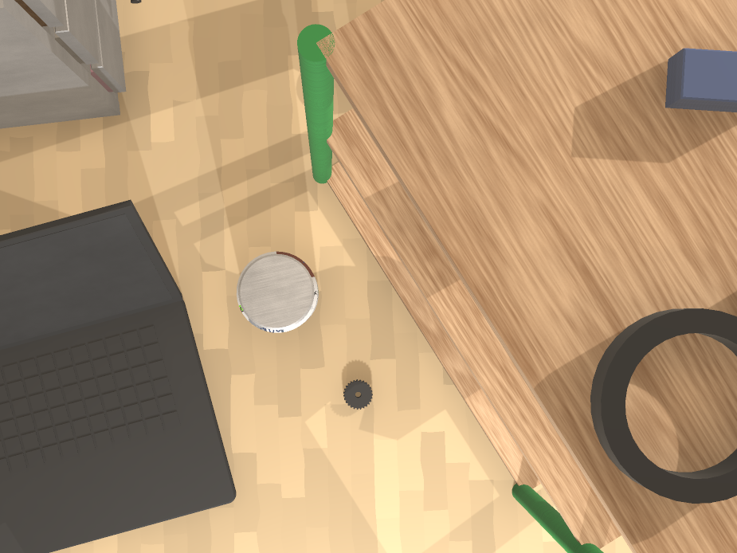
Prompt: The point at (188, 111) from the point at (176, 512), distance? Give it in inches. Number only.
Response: 17.1

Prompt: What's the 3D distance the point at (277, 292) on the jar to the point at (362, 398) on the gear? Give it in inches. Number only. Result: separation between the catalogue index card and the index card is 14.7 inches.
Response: 7.4

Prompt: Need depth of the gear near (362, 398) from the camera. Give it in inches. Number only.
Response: 48.7

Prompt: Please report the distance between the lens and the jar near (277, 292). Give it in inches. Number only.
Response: 43.9

